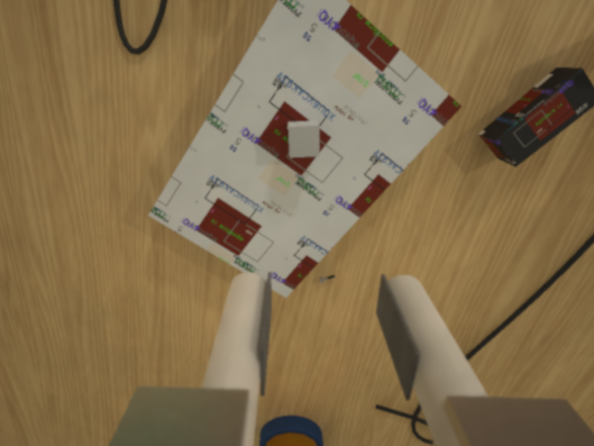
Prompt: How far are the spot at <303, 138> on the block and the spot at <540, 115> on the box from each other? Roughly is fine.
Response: It's about 0.19 m.

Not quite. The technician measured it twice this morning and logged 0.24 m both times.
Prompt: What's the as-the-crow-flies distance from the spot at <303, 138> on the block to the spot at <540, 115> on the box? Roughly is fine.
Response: Straight line: 0.24 m.

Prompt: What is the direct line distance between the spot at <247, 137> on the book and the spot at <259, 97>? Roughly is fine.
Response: It comes to 0.04 m.

